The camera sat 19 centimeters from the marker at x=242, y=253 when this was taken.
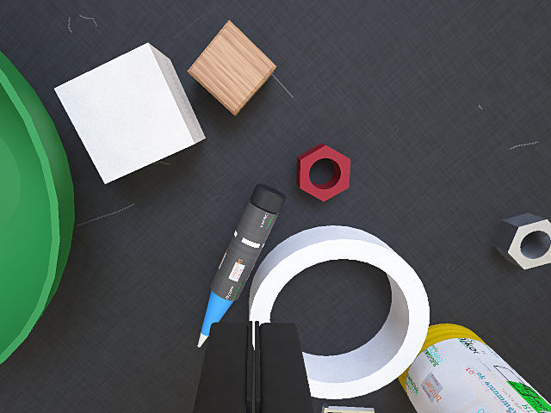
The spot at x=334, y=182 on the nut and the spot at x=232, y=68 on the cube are 8 centimeters apart.
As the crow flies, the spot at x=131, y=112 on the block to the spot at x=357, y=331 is 18 centimeters.
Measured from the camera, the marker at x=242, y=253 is 19 centimeters away.
